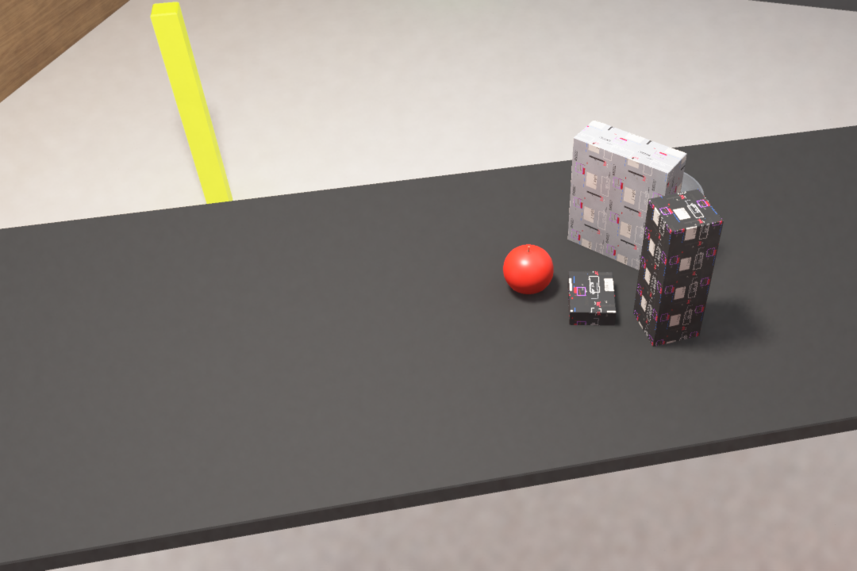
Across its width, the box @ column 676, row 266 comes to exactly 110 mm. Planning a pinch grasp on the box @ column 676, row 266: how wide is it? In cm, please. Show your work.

Real span = 11.0 cm (from the question)
So the width is 11.0 cm.
